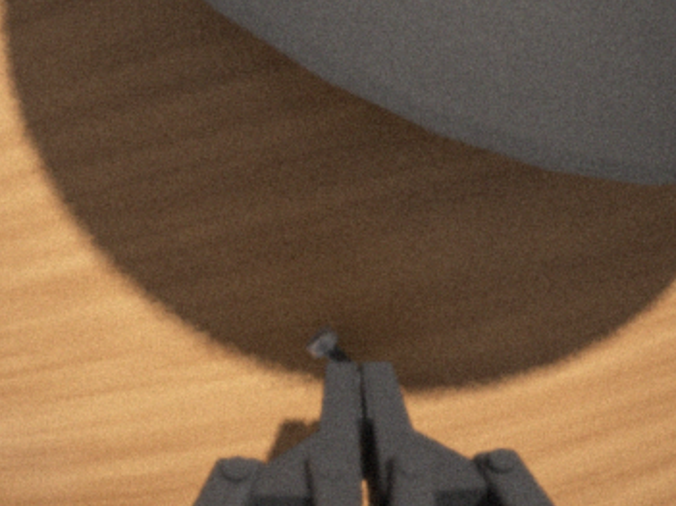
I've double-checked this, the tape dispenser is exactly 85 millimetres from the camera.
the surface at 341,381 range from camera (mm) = 106
